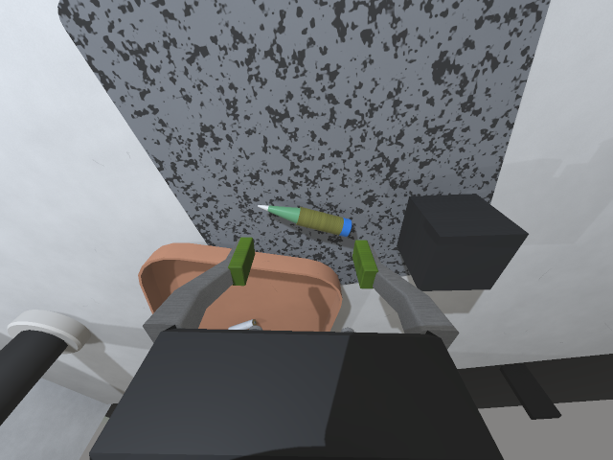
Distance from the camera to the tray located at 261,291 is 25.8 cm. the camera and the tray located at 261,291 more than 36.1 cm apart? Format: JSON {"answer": false}
